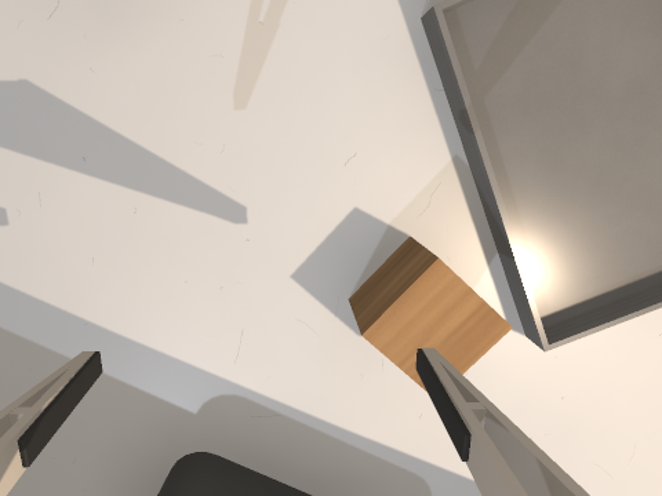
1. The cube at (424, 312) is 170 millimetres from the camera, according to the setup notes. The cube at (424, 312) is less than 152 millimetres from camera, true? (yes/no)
No.
